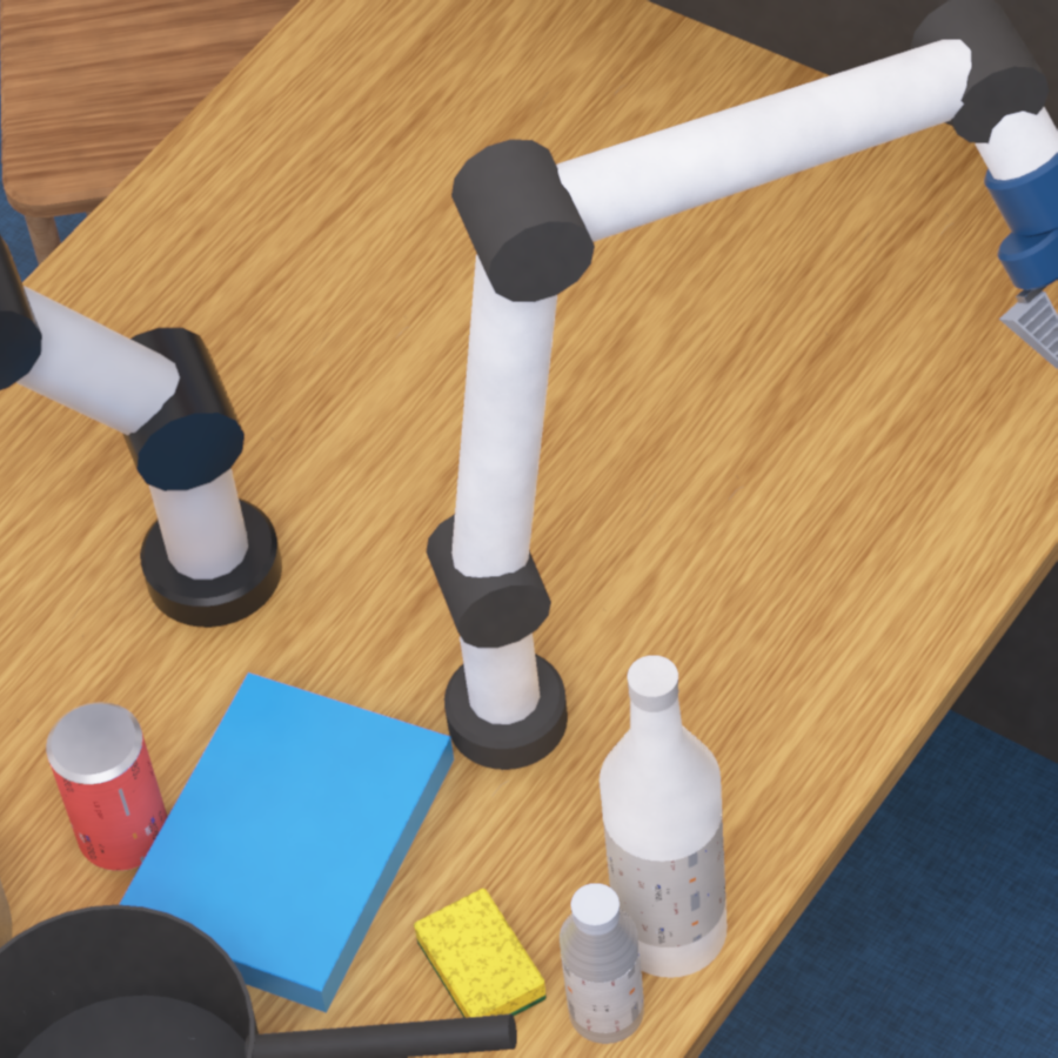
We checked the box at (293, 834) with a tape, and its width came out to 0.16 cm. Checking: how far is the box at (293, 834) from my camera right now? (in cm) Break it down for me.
0.16 cm can't be right, so I'll go by the picture.
True span ~ 16.4 cm
Edges: (188, 780), (391, 882)
Span in pixels = sqrt((391 - 188)**2 + (882 - 780)**2) = 227 px
Focal length ~ 3160 px
Depth = focal length * true span / span in pixels = 3160 * 16.4 / 227 = 228.3 cm
